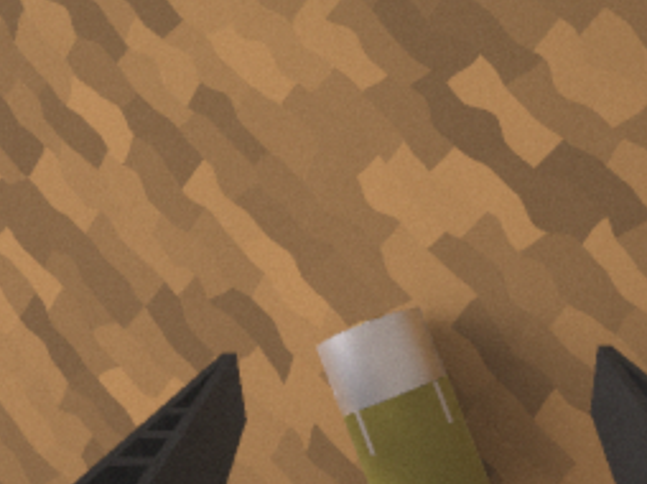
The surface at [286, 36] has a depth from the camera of 184 millimeters.
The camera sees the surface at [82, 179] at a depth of 212 millimeters.
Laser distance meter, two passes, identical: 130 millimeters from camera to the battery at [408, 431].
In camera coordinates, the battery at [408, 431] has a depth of 130 millimeters.
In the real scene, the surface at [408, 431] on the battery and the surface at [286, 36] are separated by 102 millimeters, point to point.
